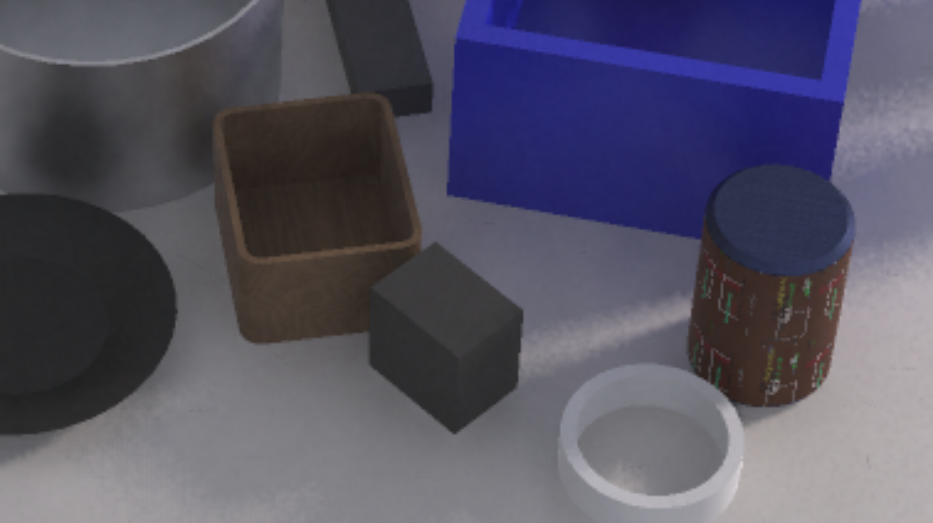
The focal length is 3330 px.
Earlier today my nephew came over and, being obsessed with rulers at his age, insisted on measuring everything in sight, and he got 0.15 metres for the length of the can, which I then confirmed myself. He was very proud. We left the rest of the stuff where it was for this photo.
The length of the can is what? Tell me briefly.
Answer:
0.15 metres end to end.
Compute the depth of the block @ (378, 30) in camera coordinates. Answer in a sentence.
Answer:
The depth is 2.22 metres.
